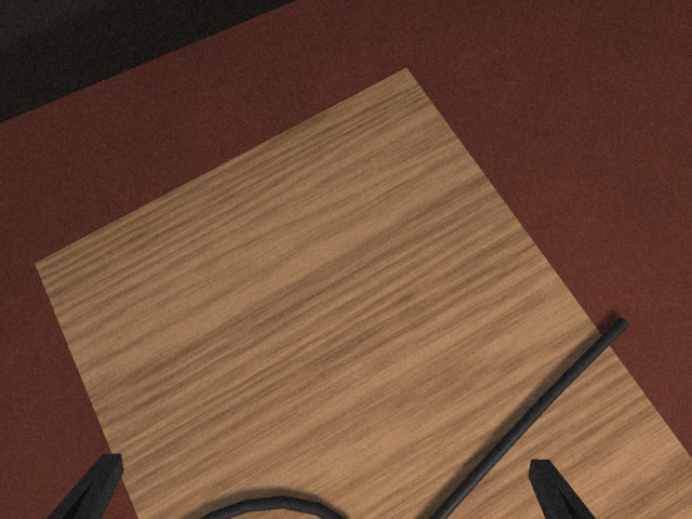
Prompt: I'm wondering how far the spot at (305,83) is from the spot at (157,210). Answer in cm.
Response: 12.8 cm.

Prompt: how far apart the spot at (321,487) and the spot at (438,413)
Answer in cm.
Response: 7.4 cm.

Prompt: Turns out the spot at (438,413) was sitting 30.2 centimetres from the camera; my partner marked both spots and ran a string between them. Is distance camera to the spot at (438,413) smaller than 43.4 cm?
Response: Yes.

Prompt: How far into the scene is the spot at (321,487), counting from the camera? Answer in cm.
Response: 29.4 cm.

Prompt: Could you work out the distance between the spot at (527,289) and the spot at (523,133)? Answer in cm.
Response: 9.7 cm.

